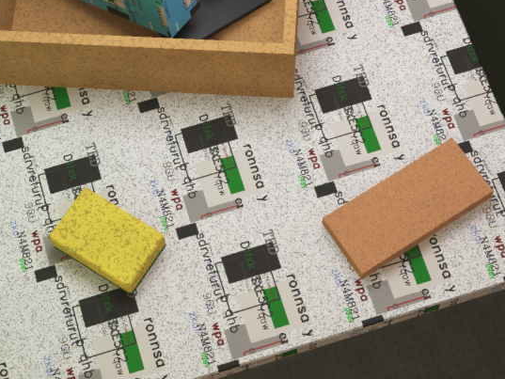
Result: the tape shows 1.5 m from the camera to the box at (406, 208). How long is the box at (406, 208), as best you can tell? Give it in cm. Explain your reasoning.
Distance from the camera = 150.0 cm, as given
Edge pixels: (340, 249), (473, 165)
Size in pixels = √((473 - 340)² + (249 - 165)²) = 157 px
Focal length ≈ 1290 px
Actual size = distance from the camera · size in pixels / focal length = 150.0 · 157 / 1290 = 18.3 cm
